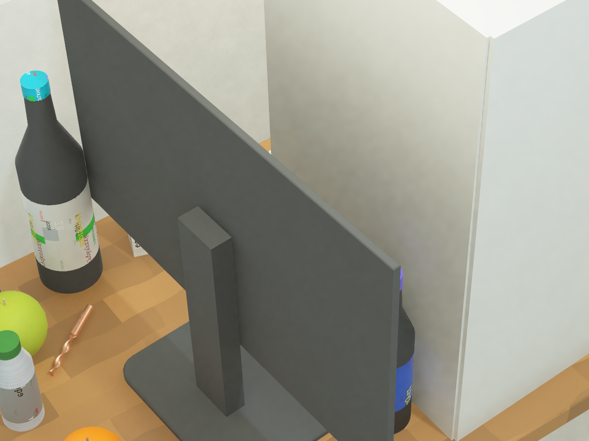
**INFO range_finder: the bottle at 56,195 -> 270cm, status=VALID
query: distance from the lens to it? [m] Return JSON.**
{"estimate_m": 2.7}

